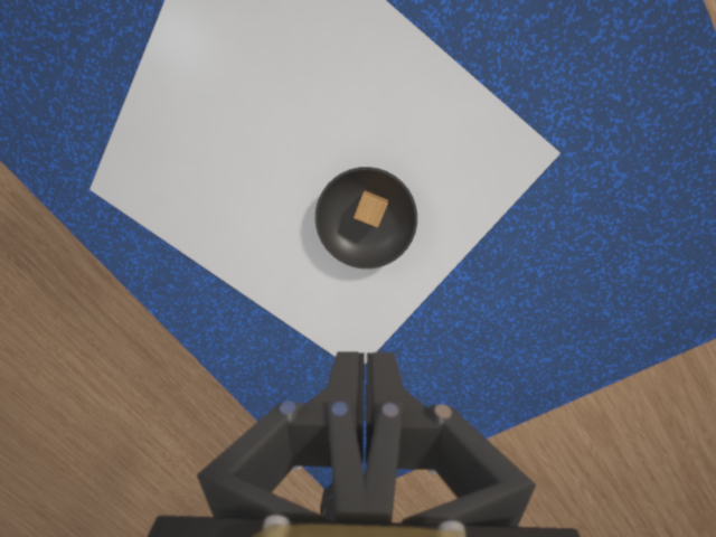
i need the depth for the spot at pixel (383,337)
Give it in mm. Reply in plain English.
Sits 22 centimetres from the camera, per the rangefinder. 220 millimetres from the camera.
